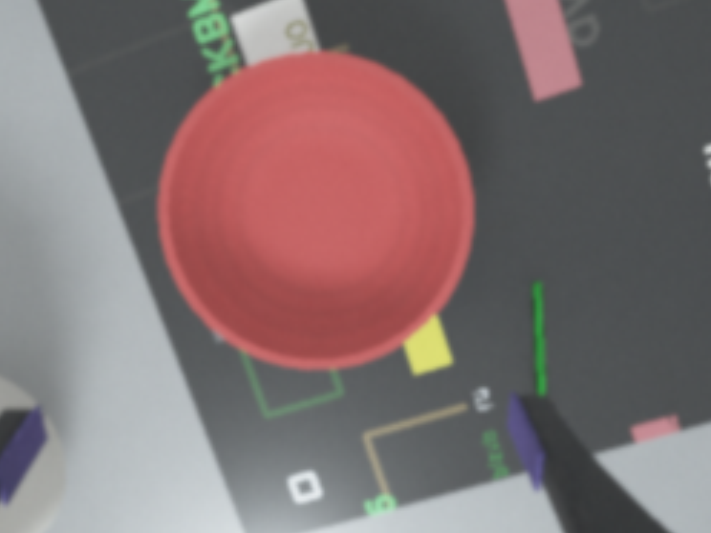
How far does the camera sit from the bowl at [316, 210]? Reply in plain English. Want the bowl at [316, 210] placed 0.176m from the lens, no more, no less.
Relative to the camera, the bowl at [316, 210] sits at a depth of 0.241m.
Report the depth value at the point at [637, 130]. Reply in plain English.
The range from the camera to the point at [637, 130] is 0.235m.
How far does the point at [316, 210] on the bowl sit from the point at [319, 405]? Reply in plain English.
The point at [316, 210] on the bowl and the point at [319, 405] are 0.071m apart.
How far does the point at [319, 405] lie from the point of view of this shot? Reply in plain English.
The camera sees the point at [319, 405] at a depth of 0.256m.
